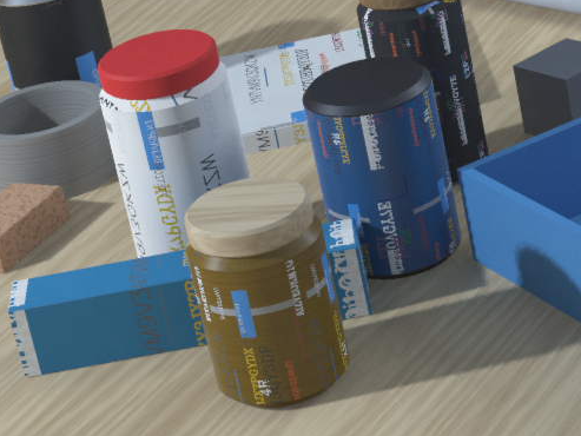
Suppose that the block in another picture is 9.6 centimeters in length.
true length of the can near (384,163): 12 centimeters
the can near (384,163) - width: 7 centimeters
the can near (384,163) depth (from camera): 137 centimeters
